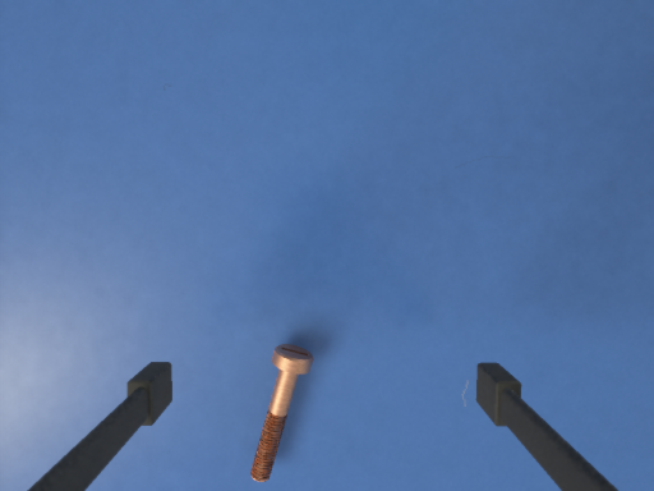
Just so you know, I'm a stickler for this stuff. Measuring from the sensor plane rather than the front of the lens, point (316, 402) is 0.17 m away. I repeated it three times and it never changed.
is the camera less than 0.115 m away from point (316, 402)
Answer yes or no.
no
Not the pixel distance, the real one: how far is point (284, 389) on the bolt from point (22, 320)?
0.108 m
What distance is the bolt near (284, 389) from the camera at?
0.157 m
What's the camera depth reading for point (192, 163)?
0.159 m
